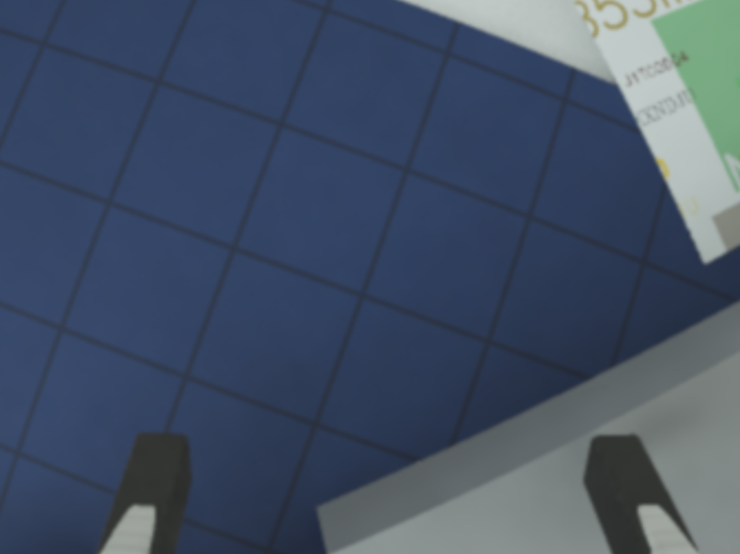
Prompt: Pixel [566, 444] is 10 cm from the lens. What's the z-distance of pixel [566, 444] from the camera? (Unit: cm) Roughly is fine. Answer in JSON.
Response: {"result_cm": 10}

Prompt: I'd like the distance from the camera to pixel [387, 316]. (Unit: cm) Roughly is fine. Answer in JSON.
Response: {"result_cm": 13}

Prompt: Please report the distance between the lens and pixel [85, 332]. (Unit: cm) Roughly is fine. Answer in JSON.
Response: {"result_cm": 13}

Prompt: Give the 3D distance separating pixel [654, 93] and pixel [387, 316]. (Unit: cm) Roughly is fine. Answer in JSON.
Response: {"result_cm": 6}

